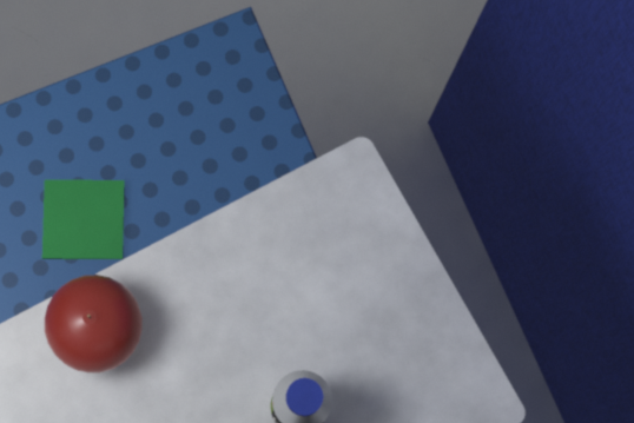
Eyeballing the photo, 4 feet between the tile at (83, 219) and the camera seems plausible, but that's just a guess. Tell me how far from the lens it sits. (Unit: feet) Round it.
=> 5 feet
